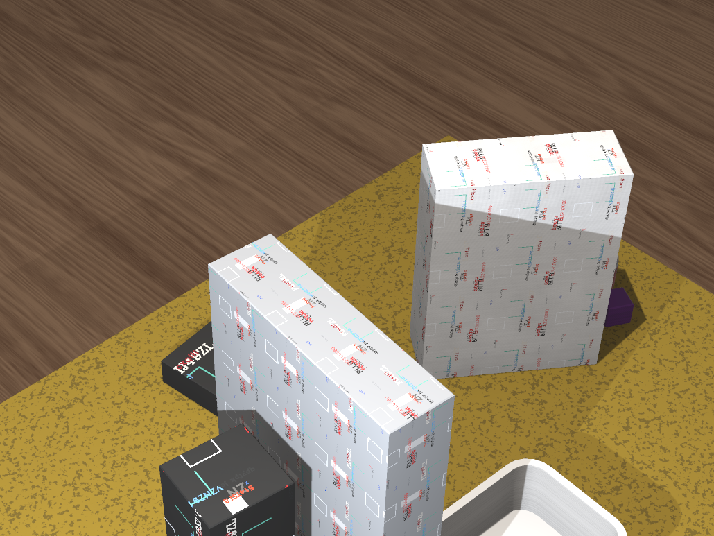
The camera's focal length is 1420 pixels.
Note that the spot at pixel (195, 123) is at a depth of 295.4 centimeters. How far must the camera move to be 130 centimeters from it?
165.4 centimeters.
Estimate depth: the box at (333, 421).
92.2 centimeters.
